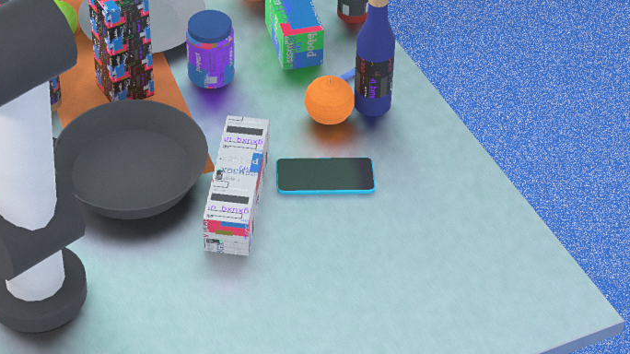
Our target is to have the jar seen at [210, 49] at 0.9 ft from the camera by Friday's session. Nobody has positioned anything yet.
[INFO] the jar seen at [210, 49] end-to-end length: 0.4 ft.
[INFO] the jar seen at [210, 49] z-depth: 7.9 ft.
